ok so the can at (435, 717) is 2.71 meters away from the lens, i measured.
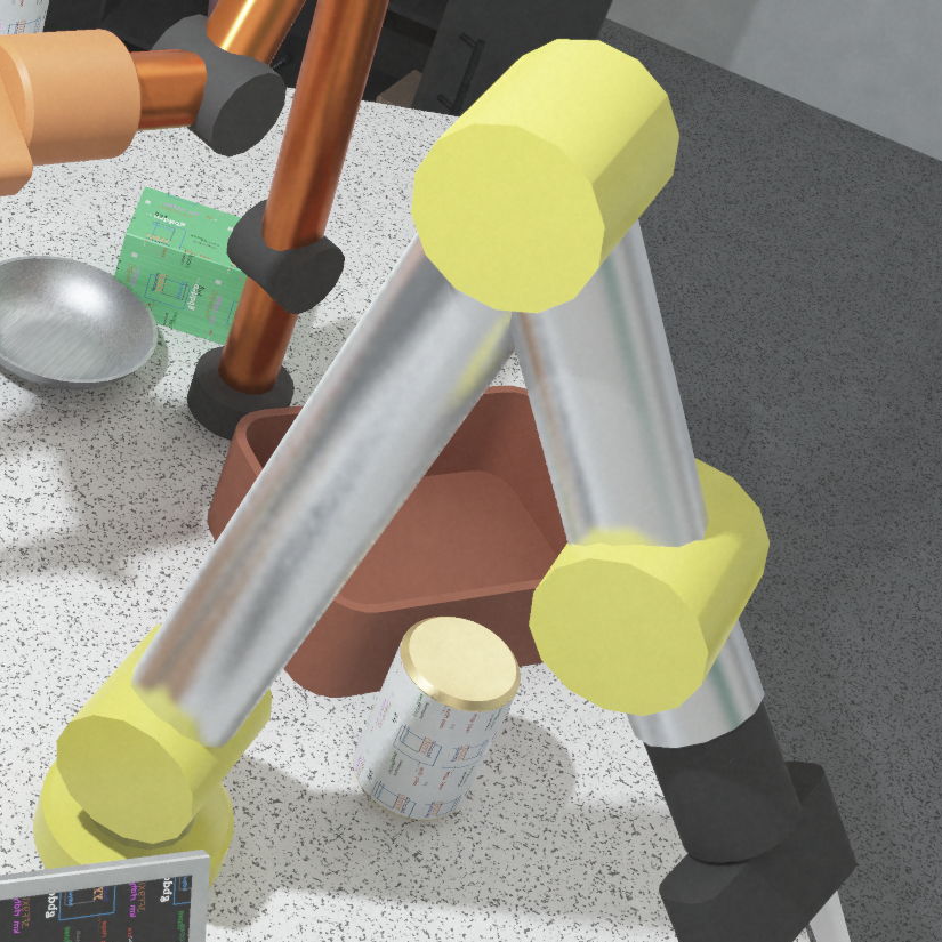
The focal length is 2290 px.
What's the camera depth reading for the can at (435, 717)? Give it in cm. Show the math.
Depth = 271.0 cm (from the question)
There's nothing to calculate: the depth is 271.0 cm.
